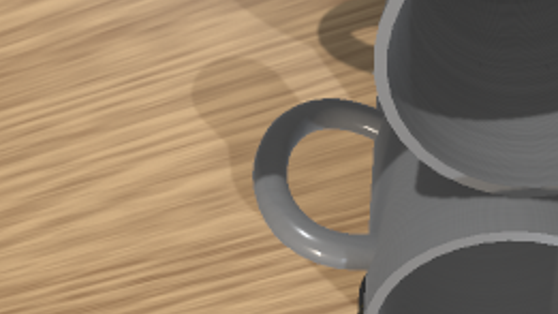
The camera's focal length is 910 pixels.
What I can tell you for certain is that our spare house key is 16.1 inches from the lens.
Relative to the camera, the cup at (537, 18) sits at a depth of 10.5 inches.
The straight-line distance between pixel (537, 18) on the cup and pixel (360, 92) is 3 inches.
